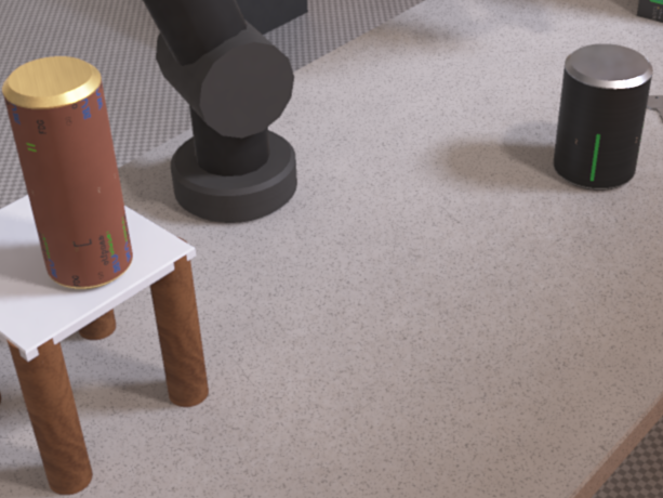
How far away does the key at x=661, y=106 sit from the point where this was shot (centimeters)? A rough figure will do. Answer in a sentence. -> The depth is 106 centimeters.
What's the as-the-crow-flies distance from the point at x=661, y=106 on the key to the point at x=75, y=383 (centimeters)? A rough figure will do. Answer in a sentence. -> I get 62 centimeters.
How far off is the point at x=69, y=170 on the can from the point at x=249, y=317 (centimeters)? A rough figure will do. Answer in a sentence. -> It's about 26 centimeters.
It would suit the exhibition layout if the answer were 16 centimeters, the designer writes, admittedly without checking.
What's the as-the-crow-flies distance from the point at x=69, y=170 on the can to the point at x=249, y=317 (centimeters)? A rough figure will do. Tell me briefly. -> Straight line: 26 centimeters.
